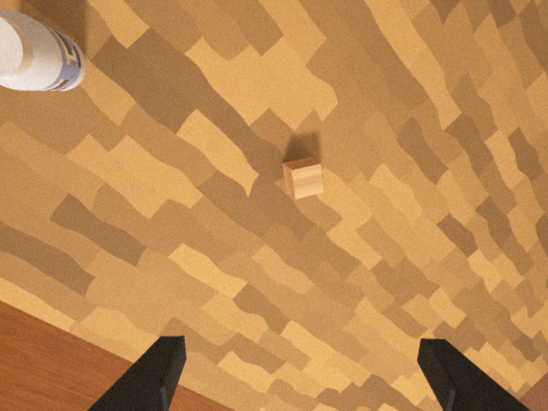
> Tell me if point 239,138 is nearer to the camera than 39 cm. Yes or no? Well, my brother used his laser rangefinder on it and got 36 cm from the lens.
yes
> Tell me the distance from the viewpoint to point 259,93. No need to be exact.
It's 35 cm away.
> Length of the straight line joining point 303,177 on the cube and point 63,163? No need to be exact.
Straight line: 25 cm.
